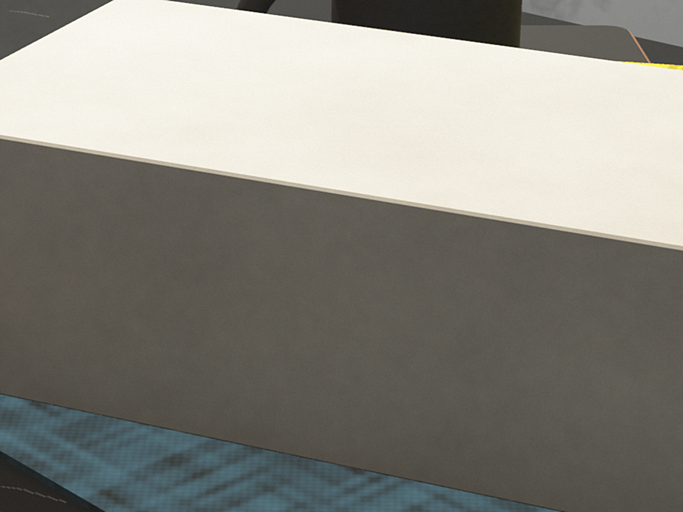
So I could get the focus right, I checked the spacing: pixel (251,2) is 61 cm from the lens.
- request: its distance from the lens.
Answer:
61 cm.
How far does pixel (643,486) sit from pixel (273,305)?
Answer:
8.8 cm.
